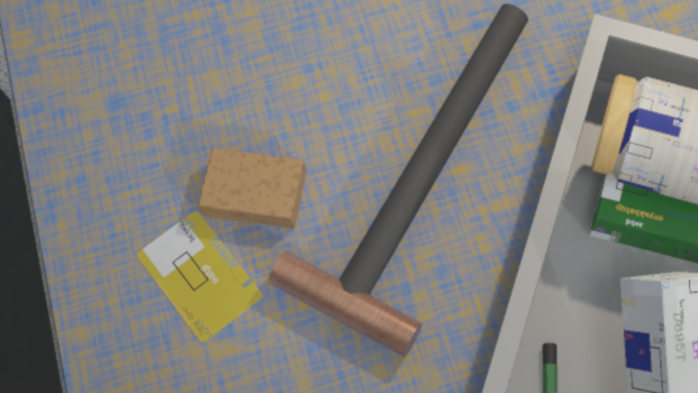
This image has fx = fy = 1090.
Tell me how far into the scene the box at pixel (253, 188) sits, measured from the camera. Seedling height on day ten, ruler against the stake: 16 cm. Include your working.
True size ≈ 7.2 cm
Opposite edges: (204, 181), (301, 194)
Apparent size = √((301 − 204)² + (194 − 181)²) = 98 px
Distance = focal length × true size ÷ apparent size = 1090 × 7.2 ÷ 98 = 80.1 cm
